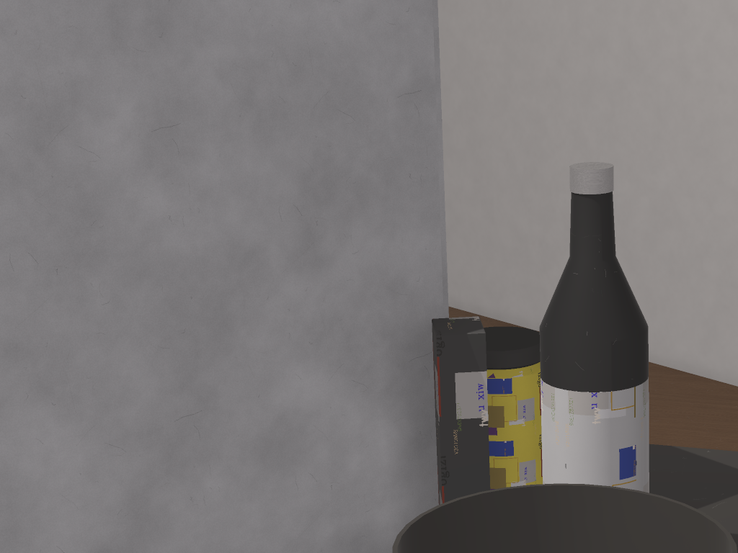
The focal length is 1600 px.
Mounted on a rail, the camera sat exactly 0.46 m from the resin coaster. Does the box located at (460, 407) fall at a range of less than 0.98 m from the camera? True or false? False.
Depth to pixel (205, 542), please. 1.11 m.
